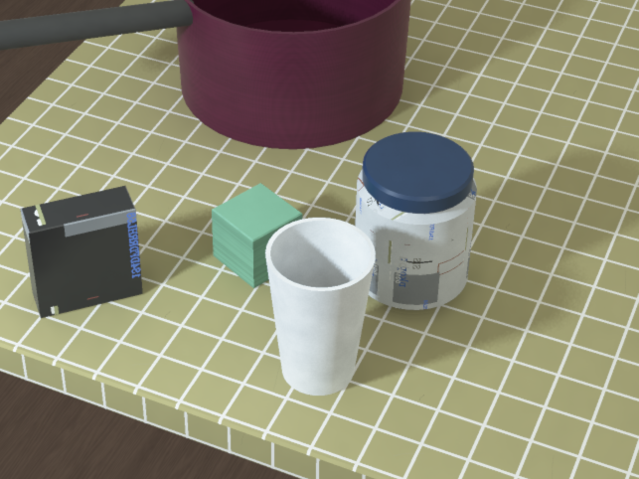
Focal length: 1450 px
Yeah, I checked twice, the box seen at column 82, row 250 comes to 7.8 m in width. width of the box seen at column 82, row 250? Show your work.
7.8 m can't be right, so I'll go by the picture.
Distance from the camera ~ 101.4 cm
Edges: (28, 263), (137, 239)
Size in the image = sqrt((137 - 28)**2 + (263 - 239)**2) = 112 px
Actual size = distance from the camera * size in the image / focal length = 101.4 * 112 / 1450 = 7.8 cm
